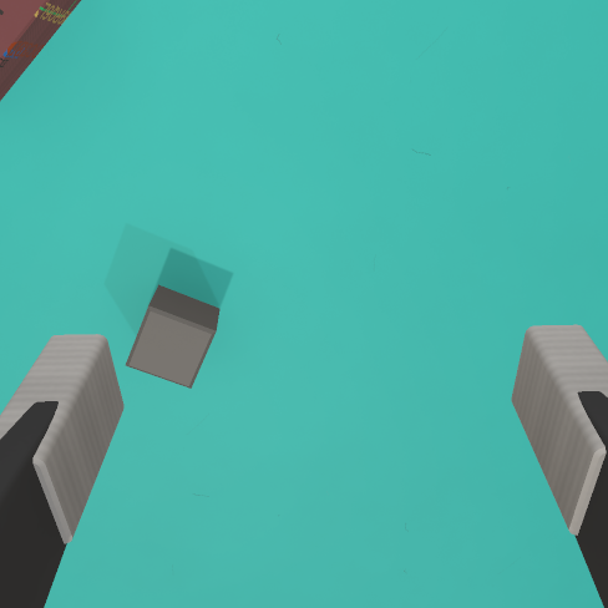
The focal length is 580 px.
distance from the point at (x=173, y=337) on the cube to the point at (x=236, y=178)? Approx. 7.5 cm.
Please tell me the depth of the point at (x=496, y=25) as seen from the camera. Approx. 24.7 cm.
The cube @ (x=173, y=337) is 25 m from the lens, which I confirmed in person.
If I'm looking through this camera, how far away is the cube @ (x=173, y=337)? That 25 m doesn't fit this picture. I'd estimate 25.3 cm.
